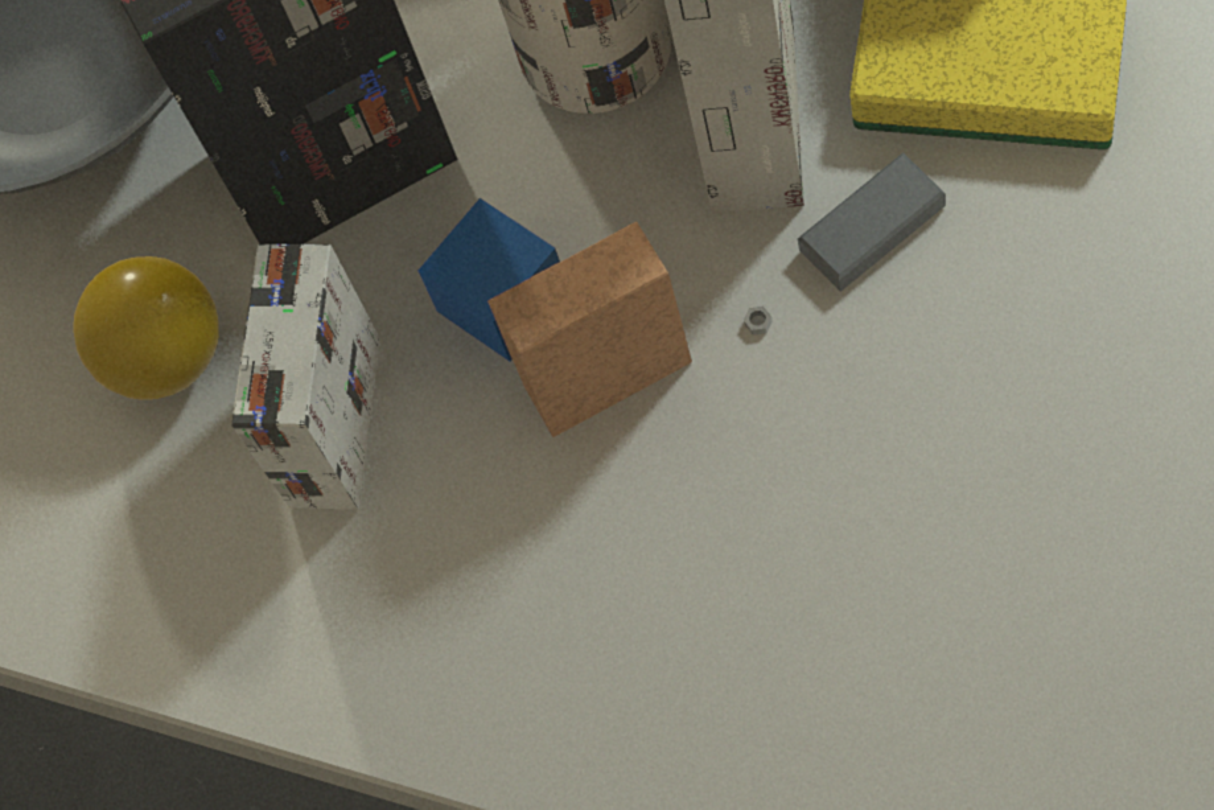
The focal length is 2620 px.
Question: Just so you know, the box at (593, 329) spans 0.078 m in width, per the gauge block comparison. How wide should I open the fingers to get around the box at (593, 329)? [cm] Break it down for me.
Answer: Real size ~ 7.8 cm, as given
So the width is 7.8 cm.
